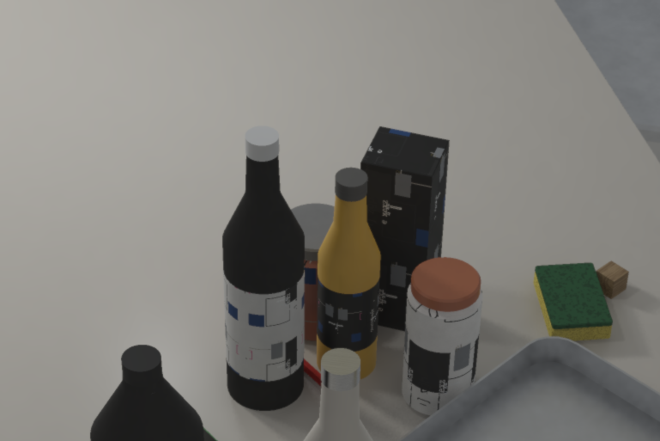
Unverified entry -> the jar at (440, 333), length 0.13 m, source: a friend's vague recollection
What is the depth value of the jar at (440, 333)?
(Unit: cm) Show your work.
Actual size ≈ 15.5 cm
Opposite edges: (434, 412), (448, 257)
Size in the image = sqrt((448 - 434)^2 + (412 - 257)^2) = 156 px
Focal length ≈ 1770 px
Distance = focal length * actual size / size in the image = 1770 * 15.5 / 156 = 175.9 cm
